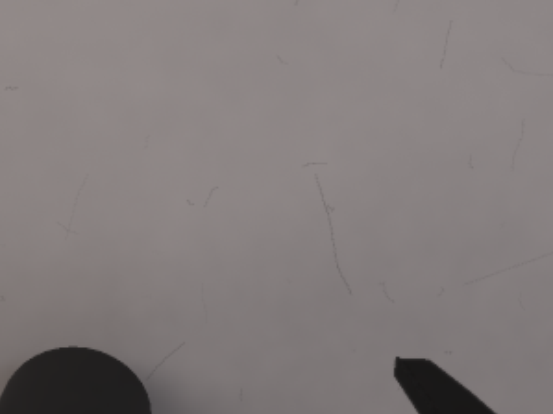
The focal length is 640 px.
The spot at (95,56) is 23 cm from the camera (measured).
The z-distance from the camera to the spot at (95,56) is 23 cm.
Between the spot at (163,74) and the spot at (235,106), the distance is 3 cm.
